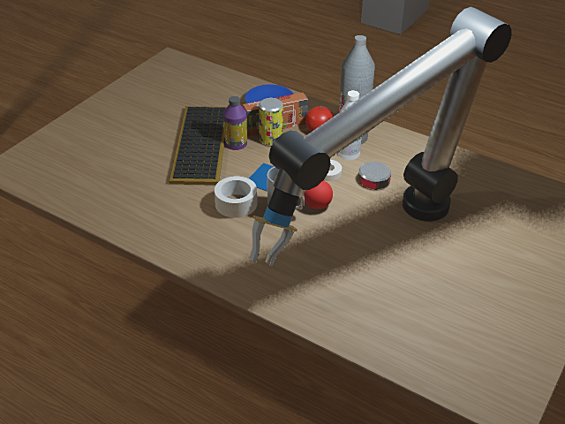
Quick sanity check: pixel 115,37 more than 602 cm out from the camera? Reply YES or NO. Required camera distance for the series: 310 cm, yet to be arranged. NO
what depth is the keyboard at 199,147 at 211 cm
